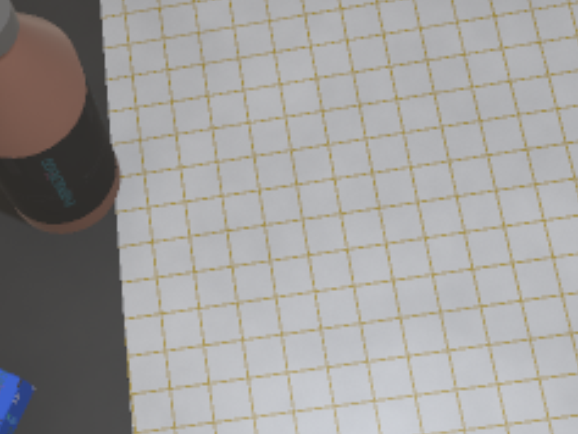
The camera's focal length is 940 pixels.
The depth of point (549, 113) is 543 mm.
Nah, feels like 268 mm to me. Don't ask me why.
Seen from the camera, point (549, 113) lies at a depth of 543 mm.
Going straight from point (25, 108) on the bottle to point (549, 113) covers 290 mm.
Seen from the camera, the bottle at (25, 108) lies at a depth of 400 mm.
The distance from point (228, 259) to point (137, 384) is 83 mm.
